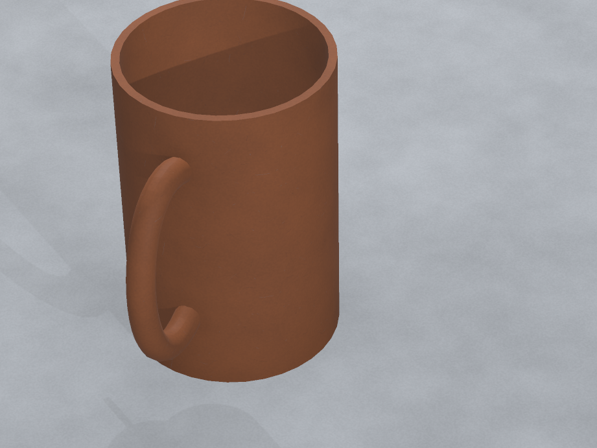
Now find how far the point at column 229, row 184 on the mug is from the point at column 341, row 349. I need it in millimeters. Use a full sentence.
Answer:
The vector from the point at column 229, row 184 on the mug to the point at column 341, row 349 has a length of 97 millimeters.
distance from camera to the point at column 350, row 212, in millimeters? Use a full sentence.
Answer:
The range from the camera to the point at column 350, row 212 is 878 millimeters.
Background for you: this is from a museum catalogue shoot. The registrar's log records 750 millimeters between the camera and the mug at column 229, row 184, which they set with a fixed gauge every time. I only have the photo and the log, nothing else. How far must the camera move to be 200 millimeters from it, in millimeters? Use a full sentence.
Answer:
That would be 550 millimeters.
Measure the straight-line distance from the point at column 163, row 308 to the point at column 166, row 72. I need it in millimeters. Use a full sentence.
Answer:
The straight-line distance between the point at column 163, row 308 and the point at column 166, row 72 is 84 millimeters.
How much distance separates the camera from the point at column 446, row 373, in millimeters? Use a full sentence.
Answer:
The camera depth at the point at column 446, row 373 is 807 millimeters.
